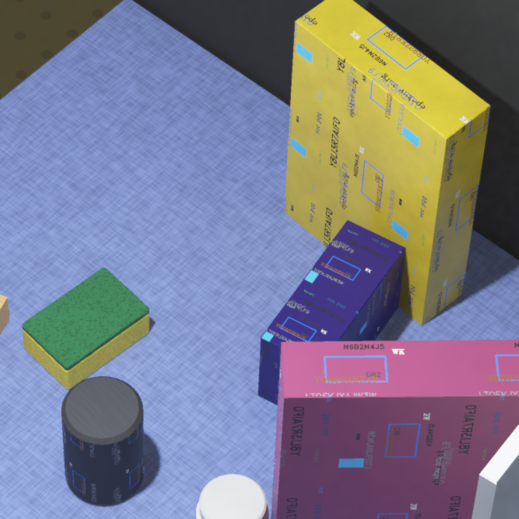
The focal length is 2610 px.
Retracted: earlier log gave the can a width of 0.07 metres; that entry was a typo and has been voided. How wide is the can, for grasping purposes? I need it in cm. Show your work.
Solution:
Depth ≈ 235.4 cm
Edges: (62, 441), (142, 439)
Size in pixels = √((142 - 62)² + (441 - 439)²) = 80 px
Physical size = depth × size in pixels / focal length = 235.4 × 80 / 2610 = 7.2 cm
